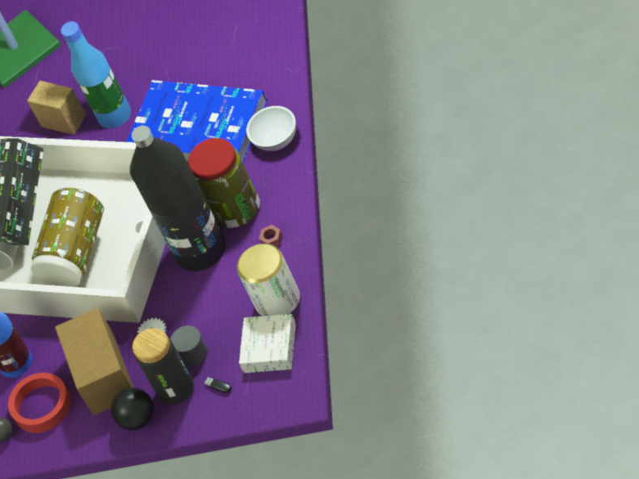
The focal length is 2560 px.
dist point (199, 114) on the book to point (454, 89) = 4 feet
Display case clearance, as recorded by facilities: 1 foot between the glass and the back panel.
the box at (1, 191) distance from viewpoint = 13.6 feet
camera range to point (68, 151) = 14 feet
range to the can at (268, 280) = 12.9 feet
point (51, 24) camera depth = 14.9 feet
